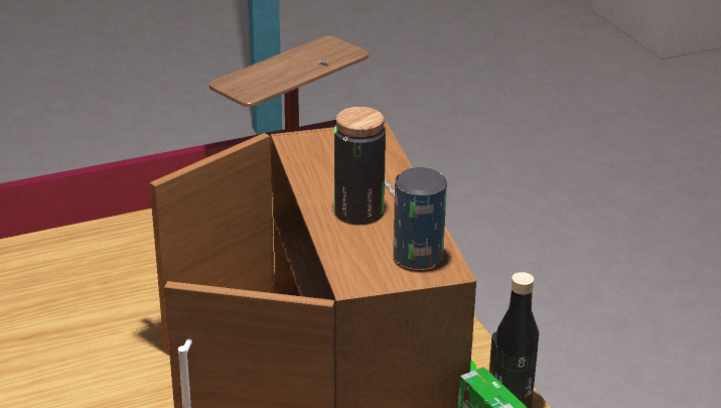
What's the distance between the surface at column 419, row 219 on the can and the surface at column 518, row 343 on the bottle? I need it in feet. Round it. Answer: My estimate is 1 ft.
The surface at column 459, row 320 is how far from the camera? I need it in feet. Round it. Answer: It's roughly 6 ft from the lens.
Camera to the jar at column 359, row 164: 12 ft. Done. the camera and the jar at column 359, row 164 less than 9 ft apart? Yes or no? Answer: No.
